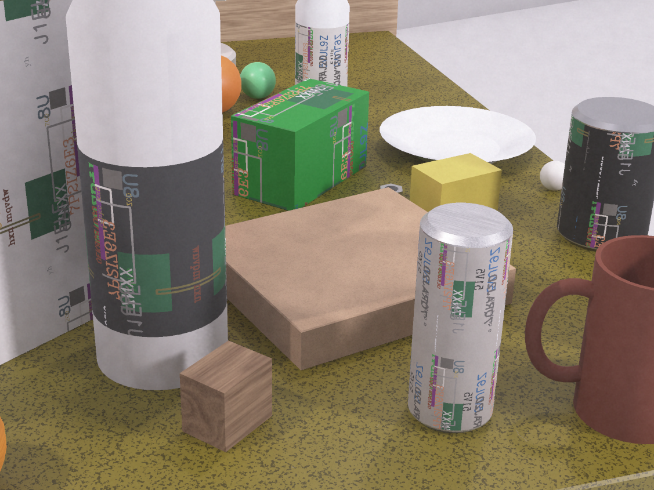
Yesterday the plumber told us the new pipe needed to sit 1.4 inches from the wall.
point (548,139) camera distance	136.7 inches
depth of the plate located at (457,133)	43.1 inches
